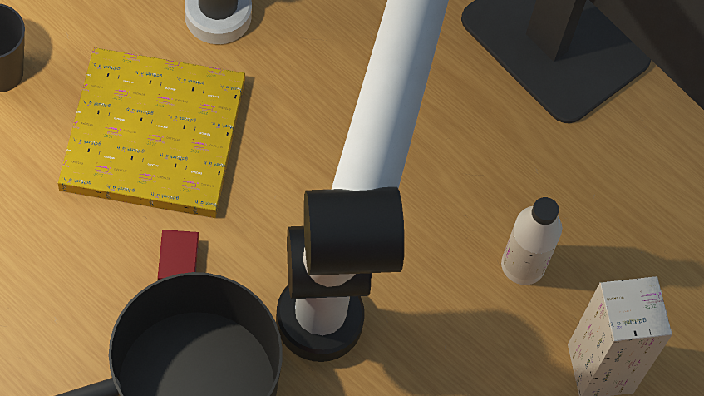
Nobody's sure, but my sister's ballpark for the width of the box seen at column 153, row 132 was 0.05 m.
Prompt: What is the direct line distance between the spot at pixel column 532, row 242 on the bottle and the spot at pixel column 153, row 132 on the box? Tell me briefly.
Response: Close to 0.51 m.

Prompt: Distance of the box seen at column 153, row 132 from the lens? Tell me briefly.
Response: Roughly 2.18 m.

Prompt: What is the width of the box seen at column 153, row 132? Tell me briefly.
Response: 0.2 m

